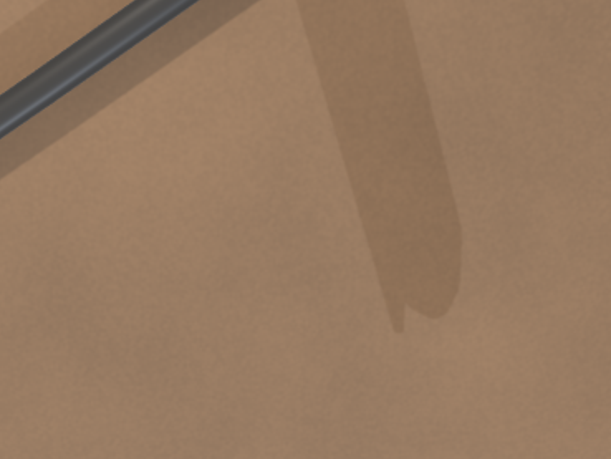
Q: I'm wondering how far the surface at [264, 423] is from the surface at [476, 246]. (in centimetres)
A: 3.7 centimeters
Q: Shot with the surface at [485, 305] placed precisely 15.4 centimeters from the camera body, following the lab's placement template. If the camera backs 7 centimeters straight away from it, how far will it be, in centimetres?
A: 22.4 centimeters
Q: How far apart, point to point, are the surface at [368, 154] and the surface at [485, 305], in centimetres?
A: 2.9 centimeters
